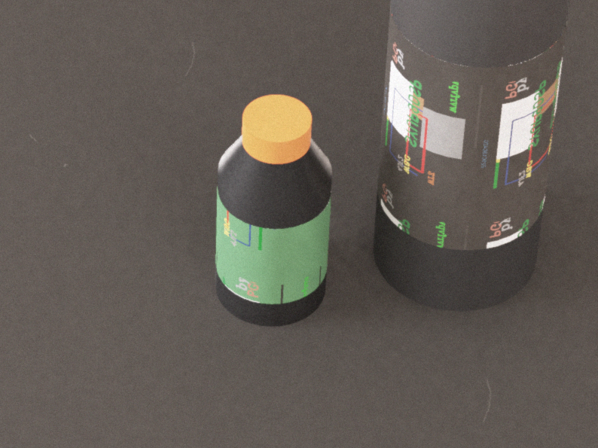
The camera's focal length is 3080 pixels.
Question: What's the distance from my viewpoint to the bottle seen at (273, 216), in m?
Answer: 1.34 m

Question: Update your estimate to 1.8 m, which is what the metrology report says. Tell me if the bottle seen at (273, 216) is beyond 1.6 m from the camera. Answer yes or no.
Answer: yes

